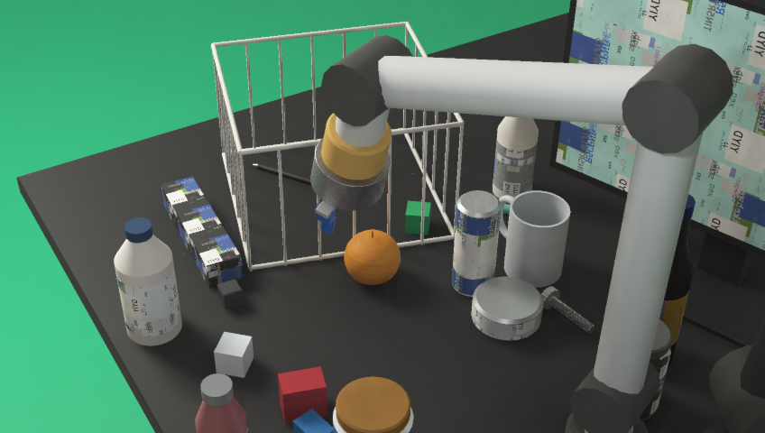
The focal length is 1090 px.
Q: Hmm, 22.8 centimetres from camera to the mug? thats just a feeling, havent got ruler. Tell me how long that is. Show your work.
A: Distance ~ 138.5 cm
Edge pixels: (534, 191), (534, 286)
Apparent size = 286 - 191 = 95 px
Physical size = distance * apparent size / focal length = 138.5 * 95 / 1090 = 12.1 cm
